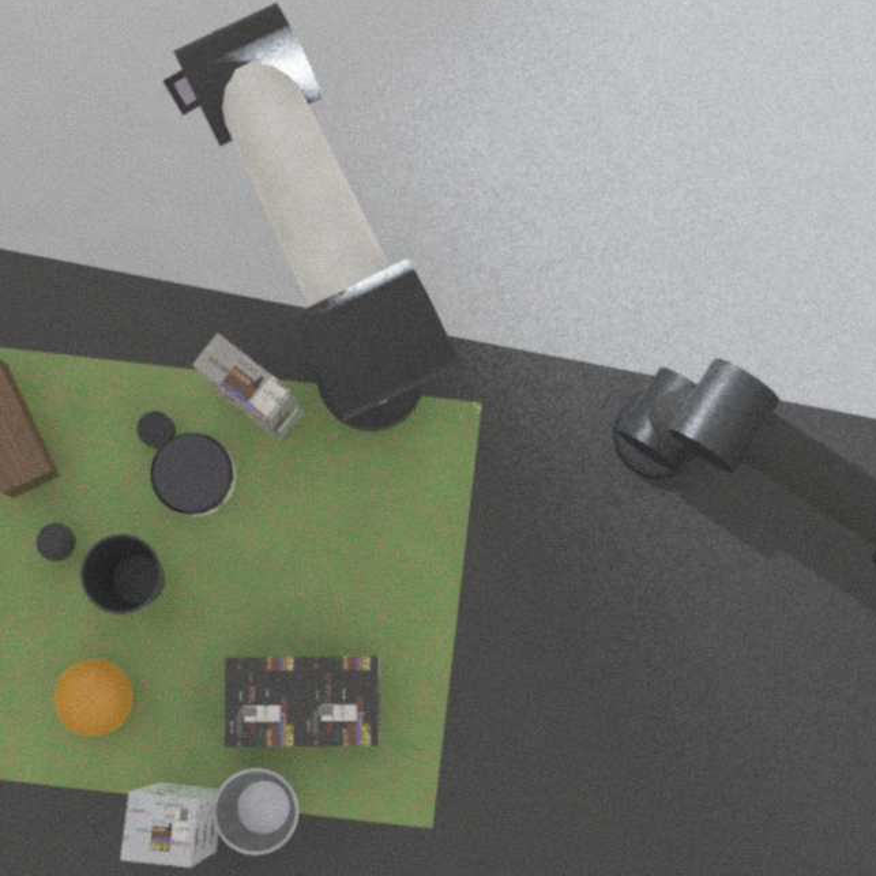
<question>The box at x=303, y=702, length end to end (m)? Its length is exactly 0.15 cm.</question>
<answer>Roughly 0.15 m. The 0.15 cm figure must have the wrong number or unit.</answer>
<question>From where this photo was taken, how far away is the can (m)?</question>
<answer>approximately 2.16 m</answer>
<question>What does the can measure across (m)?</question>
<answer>approximately 0.09 m</answer>
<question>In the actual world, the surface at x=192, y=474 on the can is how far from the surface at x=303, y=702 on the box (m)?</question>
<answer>approximately 0.26 m</answer>
